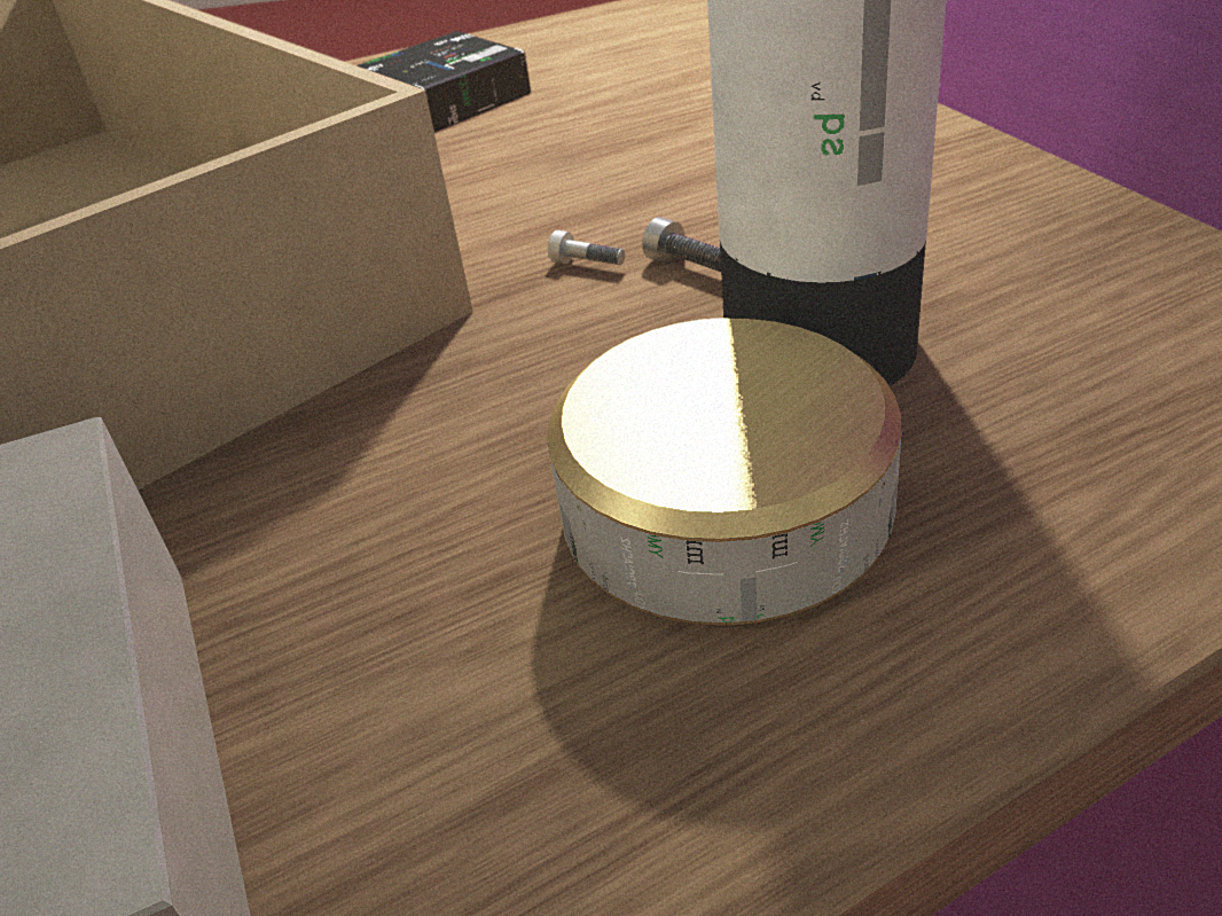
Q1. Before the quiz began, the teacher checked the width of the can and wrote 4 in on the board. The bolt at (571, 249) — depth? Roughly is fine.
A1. about 19 in

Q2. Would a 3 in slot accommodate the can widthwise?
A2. no

